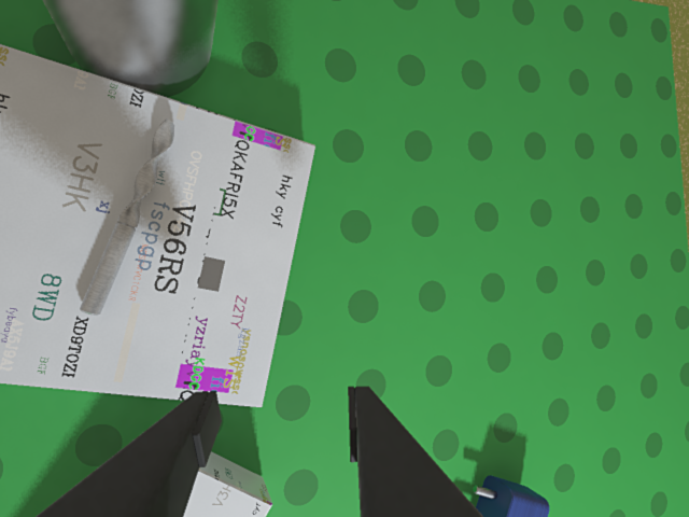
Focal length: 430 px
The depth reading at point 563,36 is 29.9 centimetres.
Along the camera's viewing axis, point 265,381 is 20.1 centimetres out.
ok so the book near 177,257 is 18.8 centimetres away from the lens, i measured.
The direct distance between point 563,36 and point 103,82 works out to 29.2 centimetres.
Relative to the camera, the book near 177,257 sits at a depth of 18.8 centimetres.
